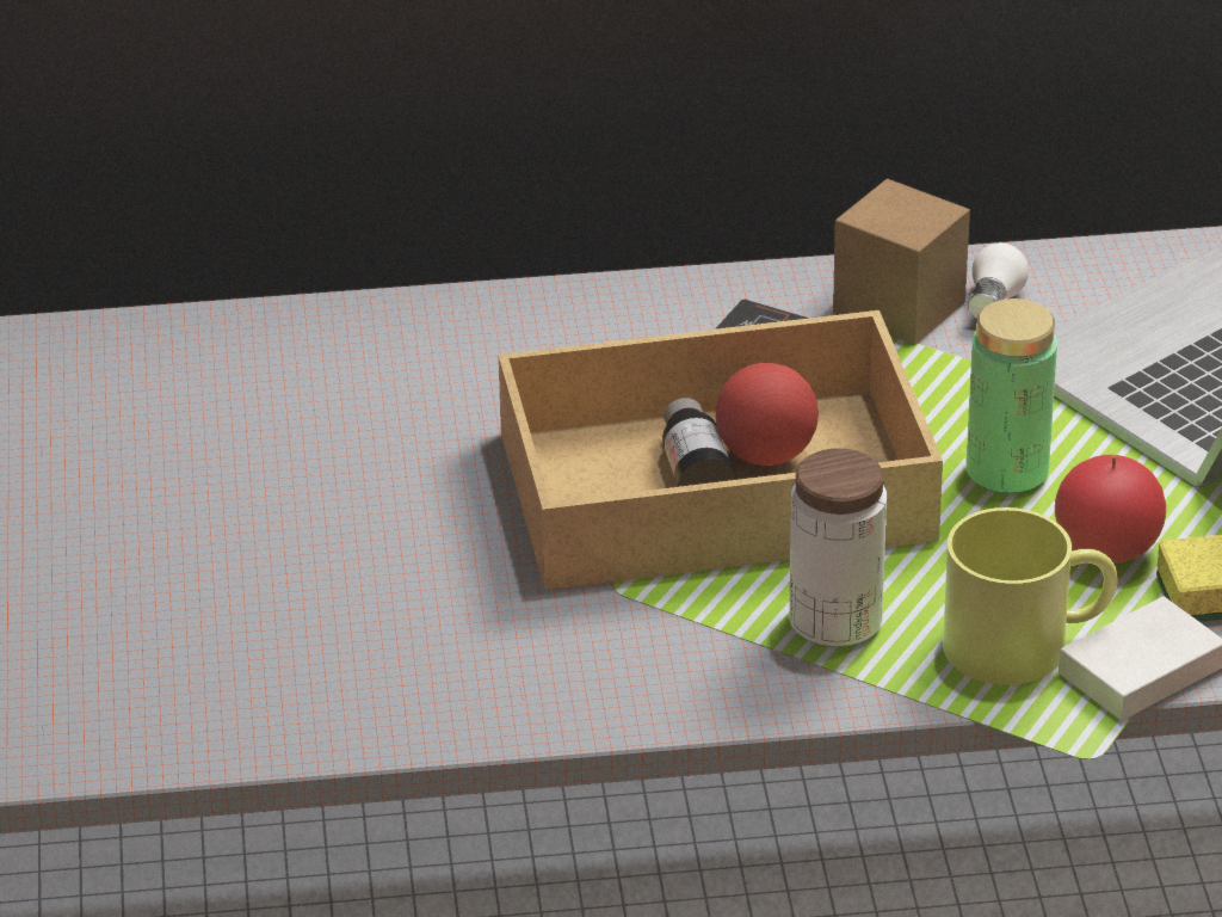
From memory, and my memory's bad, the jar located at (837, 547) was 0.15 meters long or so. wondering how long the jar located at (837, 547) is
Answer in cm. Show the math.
Depth: about 293.6 cm
Endpoints: (834, 646), (840, 448)
Size in pixels = sqrt((840 - 834)^2 + (646 - 448)^2) = 198 px
Focal length: about 4090 px
True size = depth * size in pixels / focal length = 293.6 * 198 / 4090 = 14.2 cm
